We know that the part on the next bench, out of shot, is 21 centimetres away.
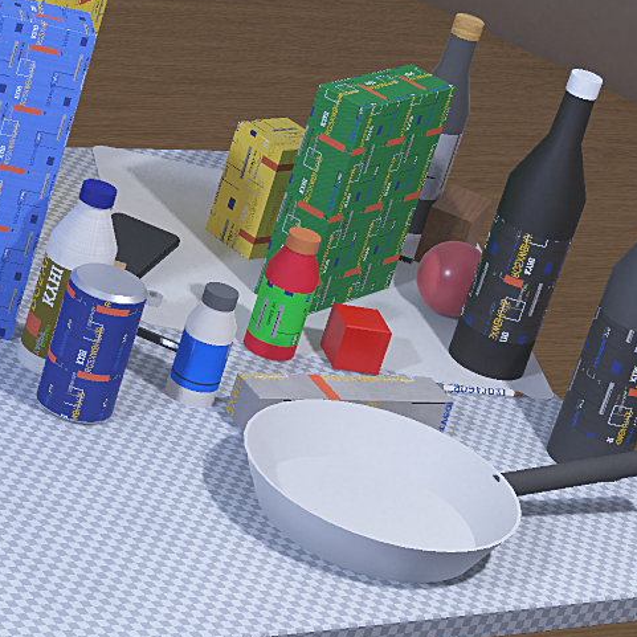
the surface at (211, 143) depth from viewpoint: 544 centimetres
